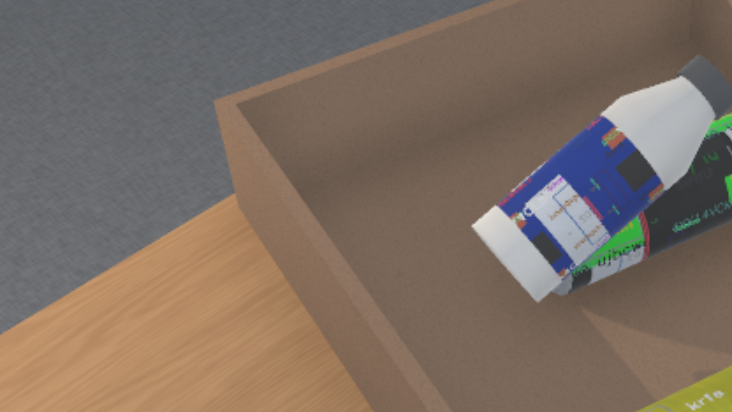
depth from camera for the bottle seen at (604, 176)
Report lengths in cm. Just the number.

71.9

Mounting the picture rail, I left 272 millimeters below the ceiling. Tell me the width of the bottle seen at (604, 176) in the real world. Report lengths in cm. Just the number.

4.6

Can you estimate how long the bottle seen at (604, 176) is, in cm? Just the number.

13.7

